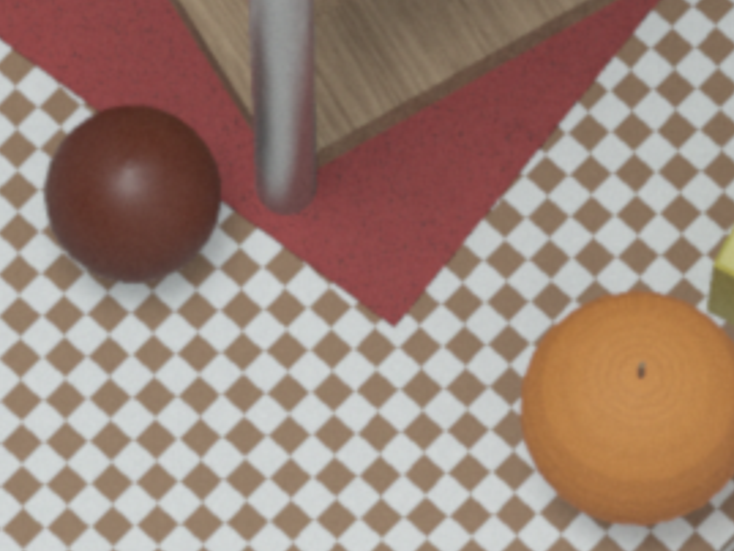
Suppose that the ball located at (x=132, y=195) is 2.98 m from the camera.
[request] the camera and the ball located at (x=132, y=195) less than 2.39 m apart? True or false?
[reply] False.
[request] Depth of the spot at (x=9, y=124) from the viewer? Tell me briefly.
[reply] The distance between the lens and the spot at (x=9, y=124) is 3.07 m.
